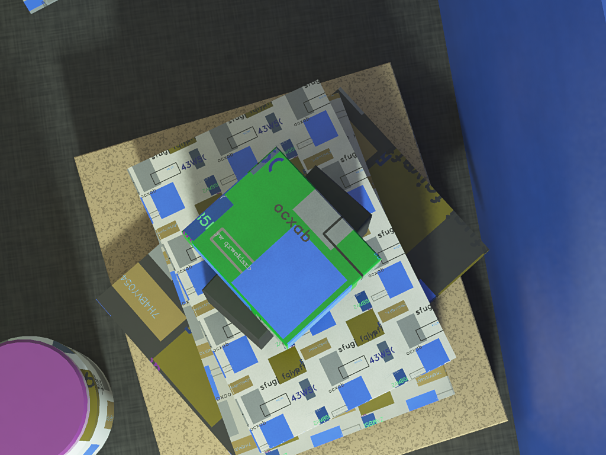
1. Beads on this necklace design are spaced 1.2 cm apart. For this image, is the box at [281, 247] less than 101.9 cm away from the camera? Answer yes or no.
yes
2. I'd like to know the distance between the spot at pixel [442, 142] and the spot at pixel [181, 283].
24.2 cm
